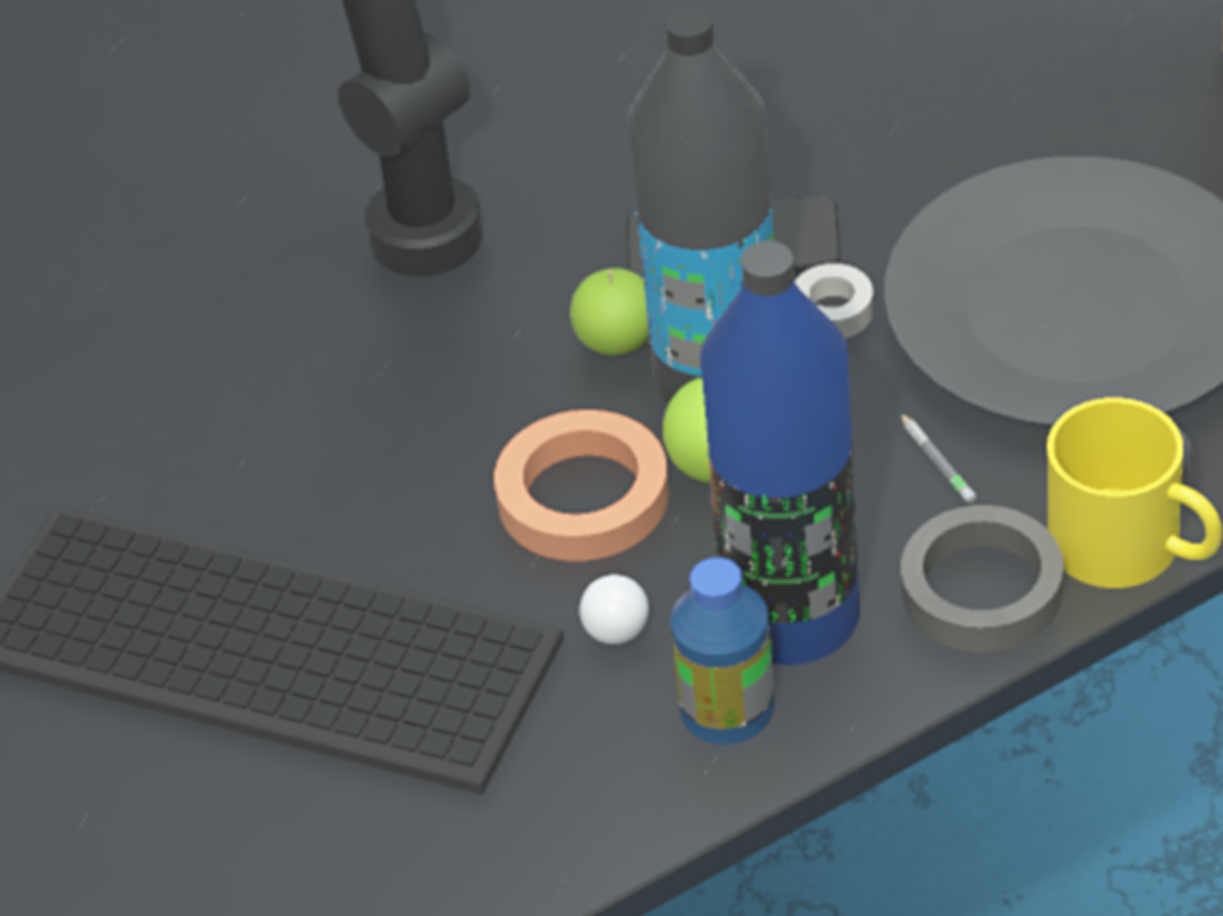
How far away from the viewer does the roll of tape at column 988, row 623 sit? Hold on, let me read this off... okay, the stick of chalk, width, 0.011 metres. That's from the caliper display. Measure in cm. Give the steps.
Real span ≈ 10.1 cm
Edge pixels: (902, 578), (1062, 578)
Span in the image = 1062 − 902 = 160 px
Focal length ≈ 3710 px
Distance from the camera = focal length × real span ÷ span in the image = 3710 × 10.1 ÷ 160 = 234.2 cm
